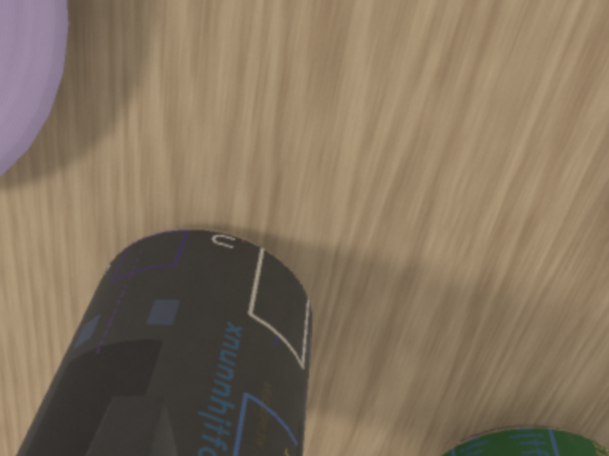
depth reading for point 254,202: 8 inches
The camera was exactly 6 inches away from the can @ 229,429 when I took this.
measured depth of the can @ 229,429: 6 inches
